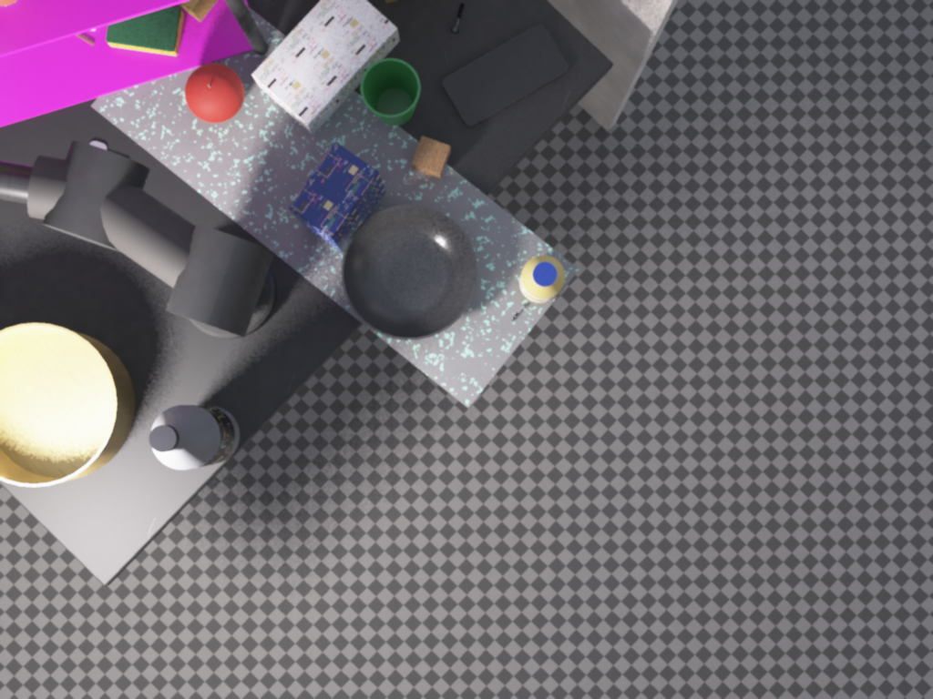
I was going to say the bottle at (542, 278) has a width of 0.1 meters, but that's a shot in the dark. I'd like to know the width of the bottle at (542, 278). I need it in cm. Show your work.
Depth: about 182.6 cm
Endpoints: (523, 269), (560, 288)
Span in the image = sqrt((560 - 523)^2 + (288 - 269)^2) = 42 px
Focal length: about 1470 px
Physical span = depth * span in the image / focal length = 182.6 * 42 / 1470 = 5.2 cm
